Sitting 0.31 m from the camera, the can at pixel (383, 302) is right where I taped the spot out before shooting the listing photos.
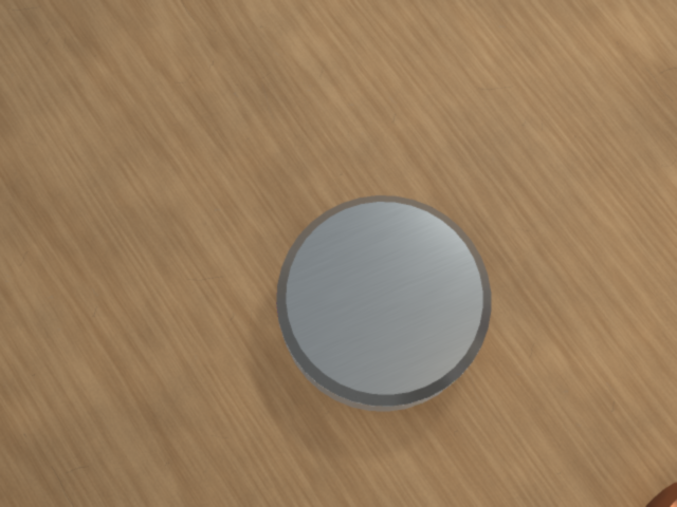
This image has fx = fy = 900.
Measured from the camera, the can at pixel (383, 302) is 0.31 m away.
